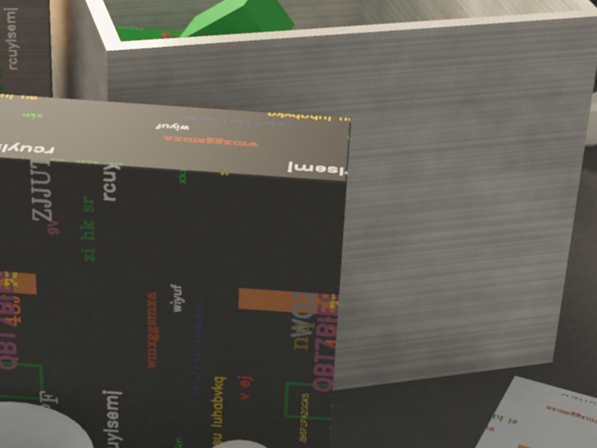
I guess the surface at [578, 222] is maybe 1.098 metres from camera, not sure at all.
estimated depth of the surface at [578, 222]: 1.135 metres
